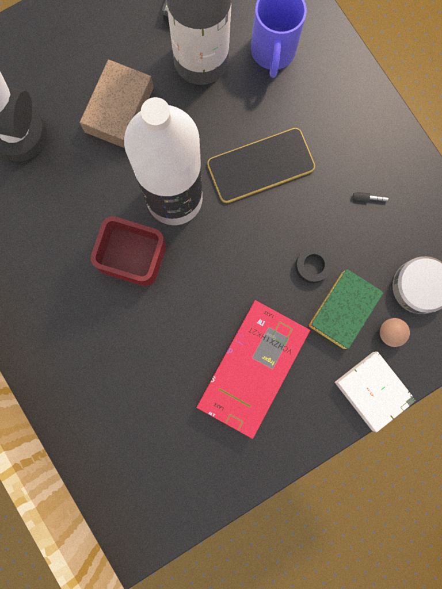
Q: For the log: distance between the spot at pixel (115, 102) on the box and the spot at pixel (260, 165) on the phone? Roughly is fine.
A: 10 inches
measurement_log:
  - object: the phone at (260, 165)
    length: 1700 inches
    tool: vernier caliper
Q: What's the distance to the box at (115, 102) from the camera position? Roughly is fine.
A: 35 inches
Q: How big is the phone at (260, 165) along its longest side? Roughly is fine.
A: That 1700 inches doesn't fit this picture. I'd estimate 6 inches.
